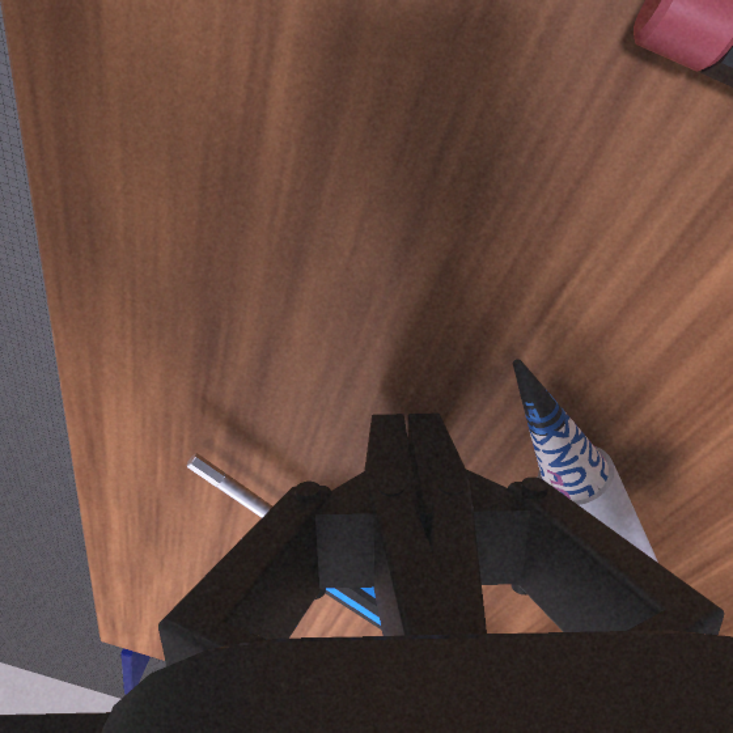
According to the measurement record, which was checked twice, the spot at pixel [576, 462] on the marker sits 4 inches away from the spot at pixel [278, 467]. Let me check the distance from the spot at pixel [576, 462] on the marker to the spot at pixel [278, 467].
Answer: Straight line: 4 inches.
